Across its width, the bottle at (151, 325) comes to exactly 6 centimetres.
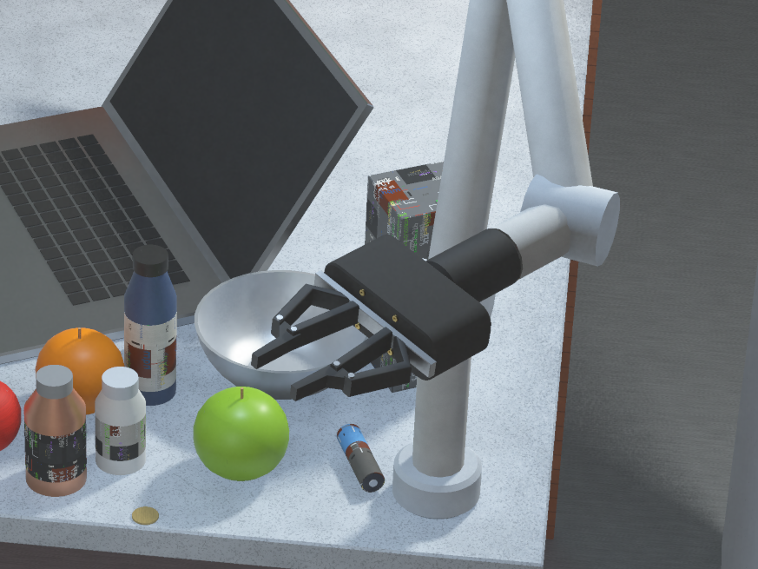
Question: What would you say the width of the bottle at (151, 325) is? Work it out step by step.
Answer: Real size ≈ 6.0 cm (given)
Answer: 6.0 cm
